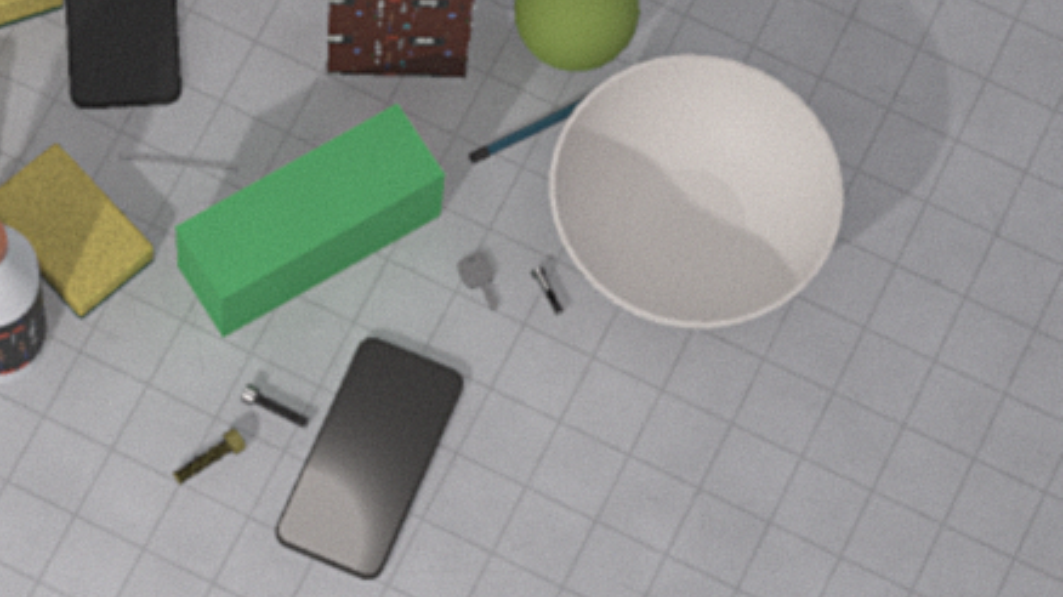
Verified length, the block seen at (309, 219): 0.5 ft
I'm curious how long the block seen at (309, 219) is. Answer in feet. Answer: 0.5
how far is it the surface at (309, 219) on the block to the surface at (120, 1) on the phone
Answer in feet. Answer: 0.7
